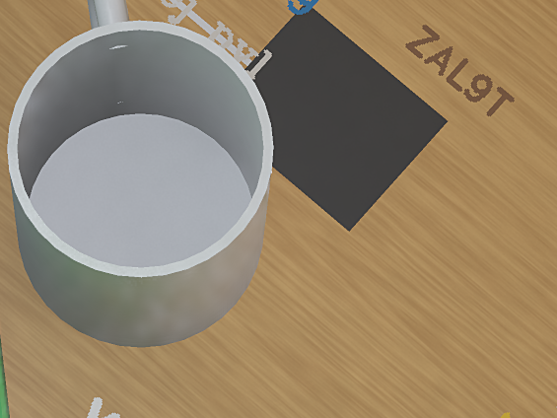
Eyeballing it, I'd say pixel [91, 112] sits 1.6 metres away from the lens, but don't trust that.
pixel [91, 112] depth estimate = 1.31 metres.
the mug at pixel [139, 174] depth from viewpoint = 1.32 metres.
